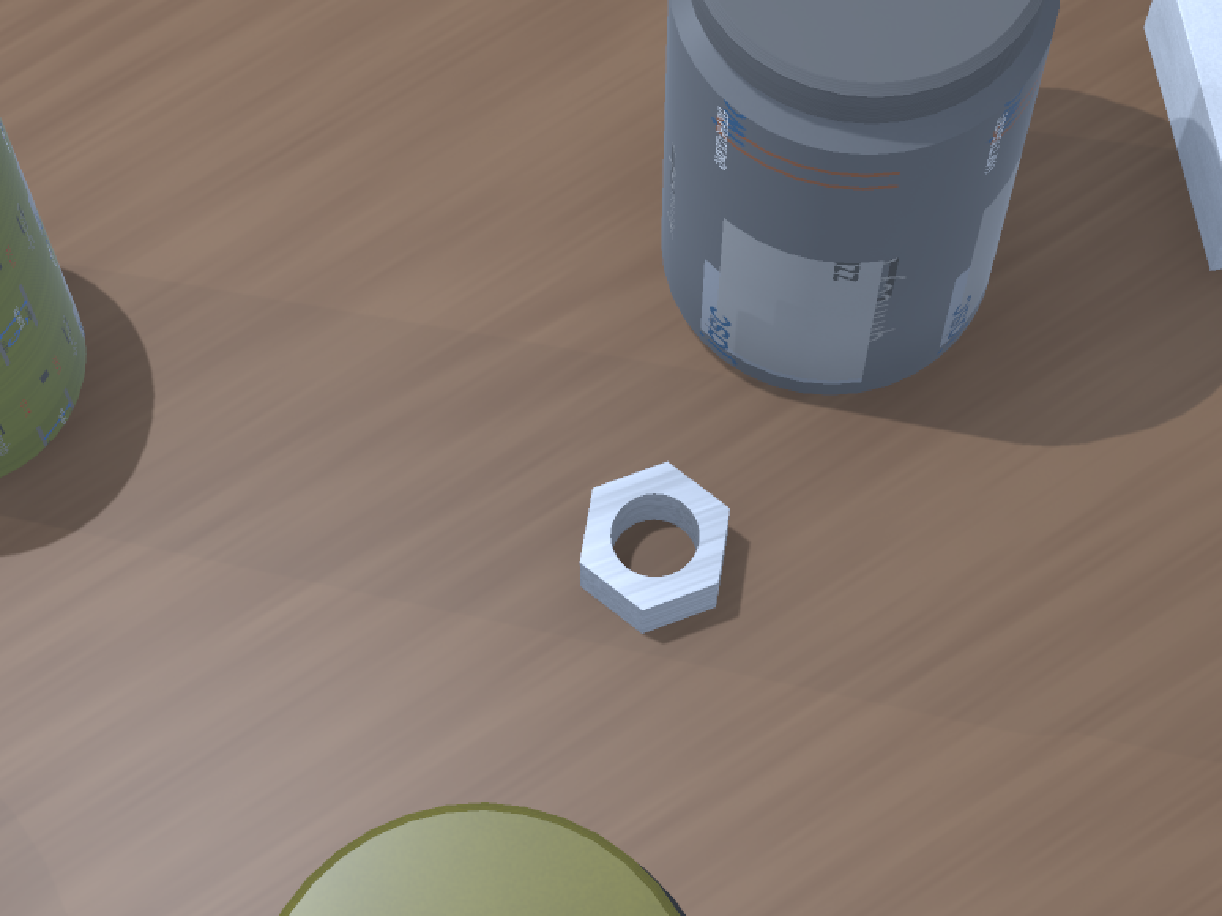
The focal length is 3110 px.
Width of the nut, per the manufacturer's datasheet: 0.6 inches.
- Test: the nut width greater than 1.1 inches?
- no
